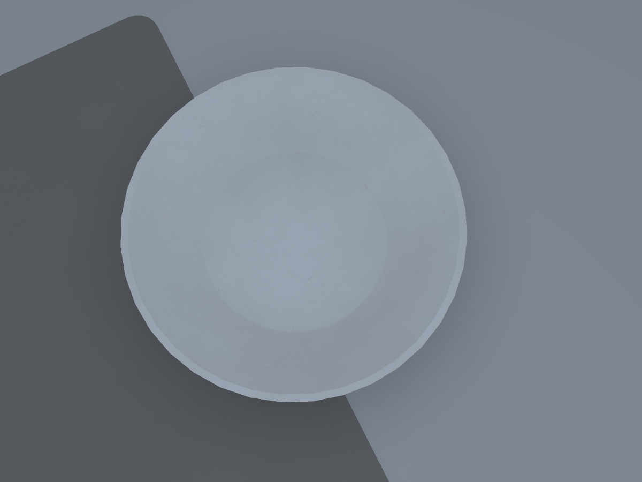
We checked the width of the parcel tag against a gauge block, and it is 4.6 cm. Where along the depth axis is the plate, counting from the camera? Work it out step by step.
Real size ≈ 14.0 cm
Opposite edges: (120, 238), (466, 230)
Size in the image = sqrt((466 - 120)^2 + (238 - 230)^2) = 346 px
Focal length ≈ 1090 px
Distance from the camera = focal length * real size / size in the image = 1090 * 14.0 / 346 = 44.1 cm
